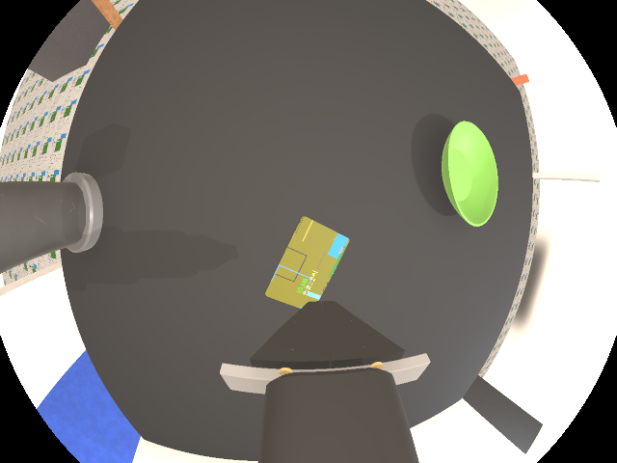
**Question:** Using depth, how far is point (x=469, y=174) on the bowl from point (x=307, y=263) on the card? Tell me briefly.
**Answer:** It comes to 271 mm.

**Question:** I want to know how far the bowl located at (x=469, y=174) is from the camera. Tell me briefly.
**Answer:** Approximately 226 mm.

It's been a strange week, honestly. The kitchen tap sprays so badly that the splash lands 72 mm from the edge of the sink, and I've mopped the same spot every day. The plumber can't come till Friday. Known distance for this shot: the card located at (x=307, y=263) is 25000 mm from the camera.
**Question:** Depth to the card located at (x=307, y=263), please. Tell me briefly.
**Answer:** It looks closer to 192 mm, so I'd double-check that 25000 mm.

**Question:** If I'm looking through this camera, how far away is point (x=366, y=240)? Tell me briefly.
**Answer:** Maybe 204 mm.

